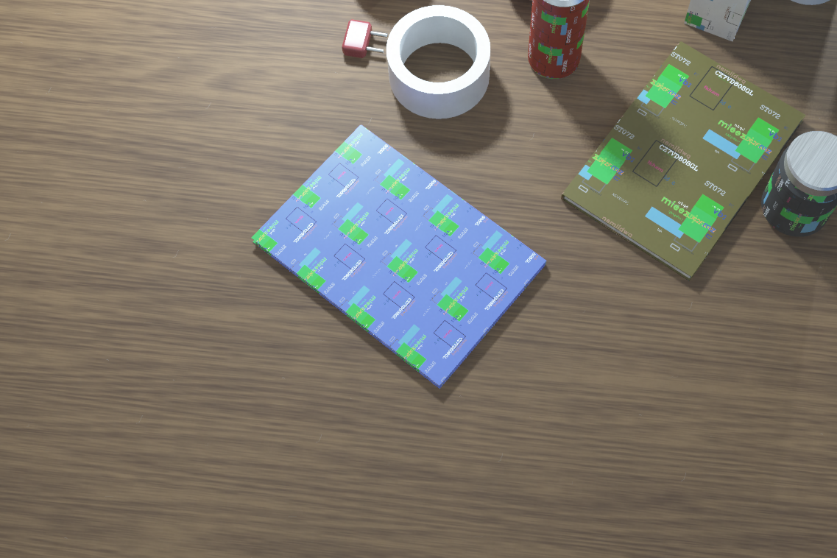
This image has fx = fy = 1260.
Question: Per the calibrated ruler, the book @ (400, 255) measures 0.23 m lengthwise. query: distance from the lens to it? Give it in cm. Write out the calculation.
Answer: Physical size = 23.0 cm (from the question)
Endpoints: (308, 179), (493, 325)
Apparent size = sqrt((493 - 308)**2 + (325 - 179)**2) = 236 px
Depth = focal length * physical size / apparent size = 1260 * 23.0 / 236 = 122.8 cm
